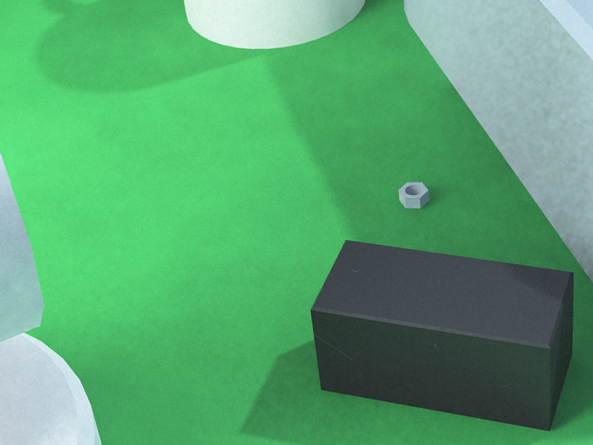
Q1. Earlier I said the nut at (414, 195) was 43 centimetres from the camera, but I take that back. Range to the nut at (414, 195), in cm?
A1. 52

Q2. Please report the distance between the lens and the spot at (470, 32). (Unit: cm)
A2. 55

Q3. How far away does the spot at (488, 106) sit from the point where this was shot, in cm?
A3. 55

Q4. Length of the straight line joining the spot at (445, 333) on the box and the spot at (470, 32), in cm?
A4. 17

